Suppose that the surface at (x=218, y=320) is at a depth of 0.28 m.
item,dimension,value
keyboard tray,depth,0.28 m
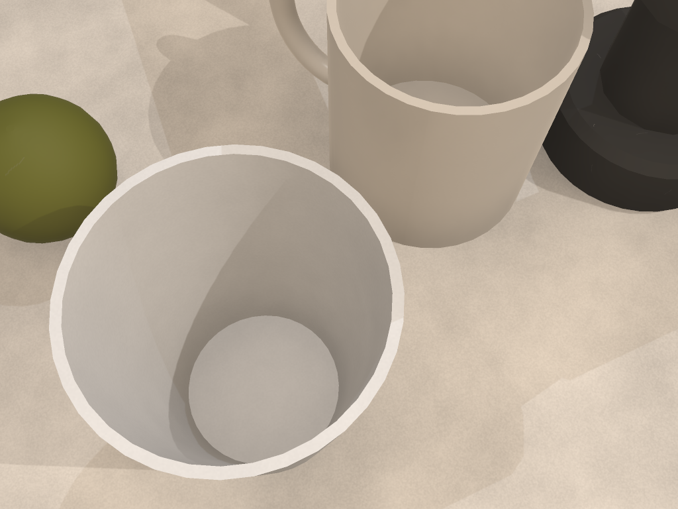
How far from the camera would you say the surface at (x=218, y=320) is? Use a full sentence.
Along the camera's viewing axis, the surface at (x=218, y=320) is 0.28 m out.
